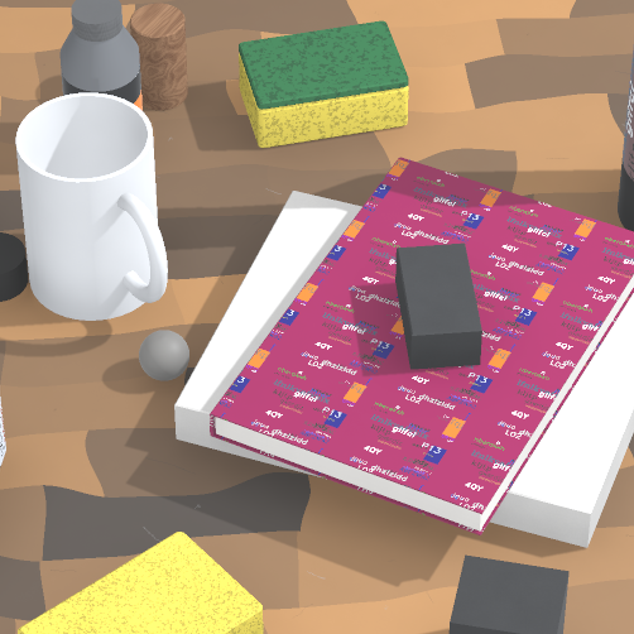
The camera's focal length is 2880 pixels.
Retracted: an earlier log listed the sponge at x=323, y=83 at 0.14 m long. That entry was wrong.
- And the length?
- Approximately 0.1 m
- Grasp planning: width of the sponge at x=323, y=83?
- Approximately 0.07 m
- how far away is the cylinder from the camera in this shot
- Approximately 1.77 m
